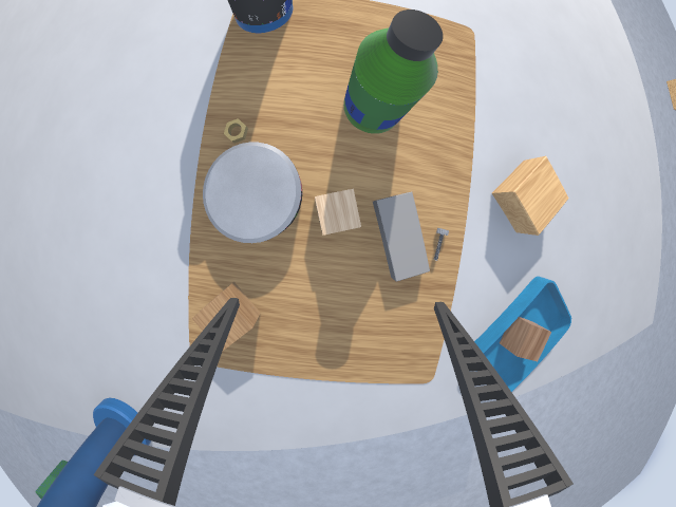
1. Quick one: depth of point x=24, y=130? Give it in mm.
224mm
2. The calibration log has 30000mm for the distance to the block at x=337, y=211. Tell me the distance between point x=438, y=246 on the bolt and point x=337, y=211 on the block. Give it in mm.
109mm
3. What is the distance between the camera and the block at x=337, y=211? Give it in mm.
30000mm can't be right. It looks like about 242mm.
